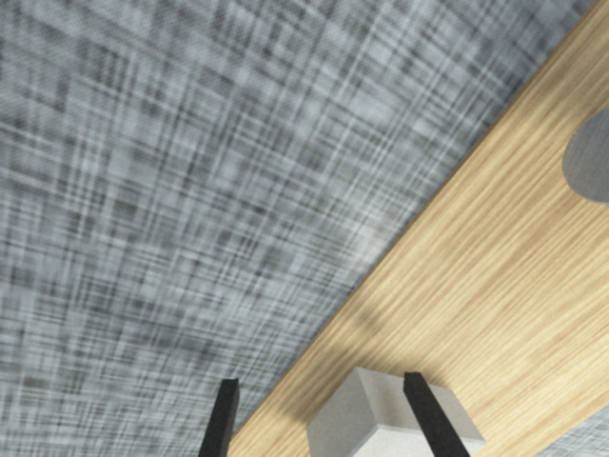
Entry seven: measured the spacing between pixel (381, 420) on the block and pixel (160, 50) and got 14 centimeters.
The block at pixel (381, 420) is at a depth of 11 centimeters.
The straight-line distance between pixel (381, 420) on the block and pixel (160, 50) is 14 centimeters.
